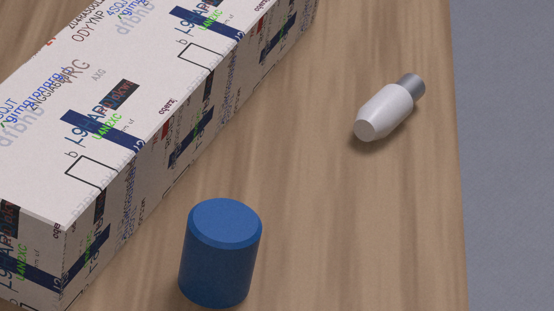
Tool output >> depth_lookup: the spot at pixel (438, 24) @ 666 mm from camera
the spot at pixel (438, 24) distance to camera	666 mm
